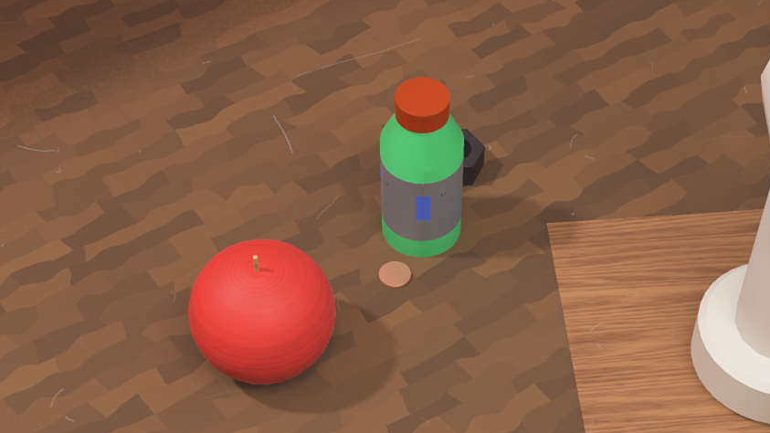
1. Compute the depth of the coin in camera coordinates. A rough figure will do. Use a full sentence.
Along the camera's viewing axis, the coin is 86 centimeters out.
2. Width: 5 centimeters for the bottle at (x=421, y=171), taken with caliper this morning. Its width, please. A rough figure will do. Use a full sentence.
Width-wise, the bottle at (x=421, y=171) comes in at 5 centimeters.
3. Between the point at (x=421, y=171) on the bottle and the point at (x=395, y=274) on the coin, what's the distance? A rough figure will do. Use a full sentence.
The direct distance between the point at (x=421, y=171) on the bottle and the point at (x=395, y=274) on the coin works out to 8 centimeters.
